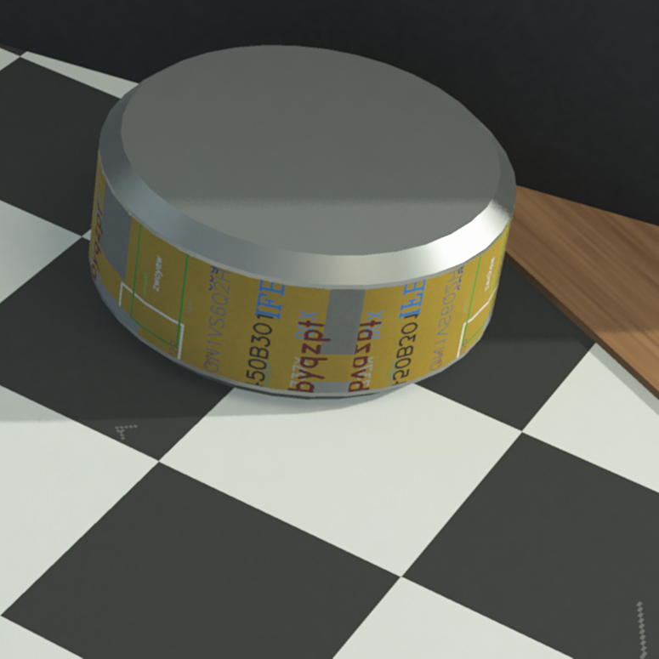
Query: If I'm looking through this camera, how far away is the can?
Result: roughly 47.2 cm
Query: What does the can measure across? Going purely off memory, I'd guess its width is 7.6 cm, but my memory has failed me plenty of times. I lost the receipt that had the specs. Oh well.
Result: roughly 8.3 cm
